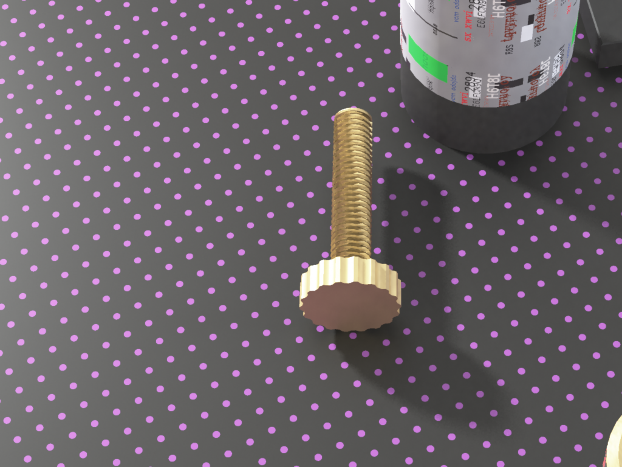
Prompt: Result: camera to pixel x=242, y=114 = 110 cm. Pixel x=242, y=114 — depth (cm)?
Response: That's given as 110 cm.

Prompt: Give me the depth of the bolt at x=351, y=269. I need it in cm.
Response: The camera is 96.4 cm from the bolt at x=351, y=269.

